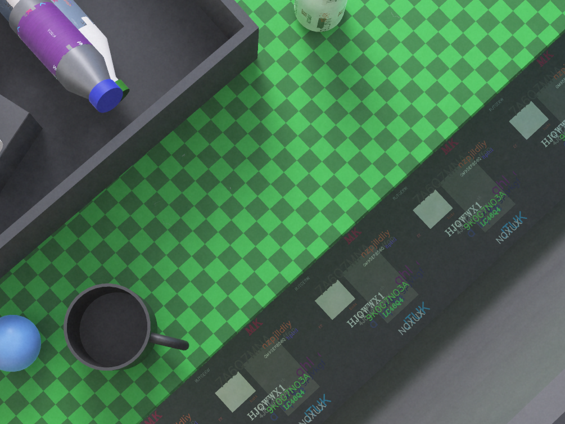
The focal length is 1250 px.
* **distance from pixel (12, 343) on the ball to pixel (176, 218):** 8.3 inches
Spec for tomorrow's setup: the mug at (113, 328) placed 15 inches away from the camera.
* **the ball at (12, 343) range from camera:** 47.8 inches
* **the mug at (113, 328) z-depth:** 50 inches
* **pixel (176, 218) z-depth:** 50.8 inches
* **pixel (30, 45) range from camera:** 47.1 inches
